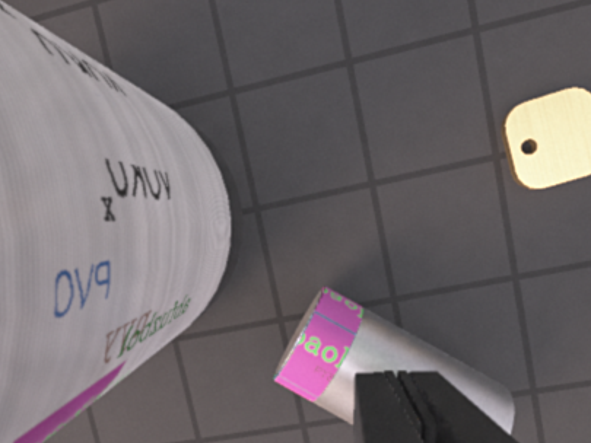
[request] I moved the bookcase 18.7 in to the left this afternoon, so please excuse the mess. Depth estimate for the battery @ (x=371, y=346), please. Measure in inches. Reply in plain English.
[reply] Seen from the camera, the battery @ (x=371, y=346) lies at a depth of 3.8 in.
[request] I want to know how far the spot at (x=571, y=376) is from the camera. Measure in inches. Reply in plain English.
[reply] Relative to the camera, the spot at (x=571, y=376) sits at a depth of 4.5 in.
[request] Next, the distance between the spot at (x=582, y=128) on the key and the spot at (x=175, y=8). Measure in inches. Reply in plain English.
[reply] The straight-line distance between the spot at (x=582, y=128) on the key and the spot at (x=175, y=8) is 4.2 in.
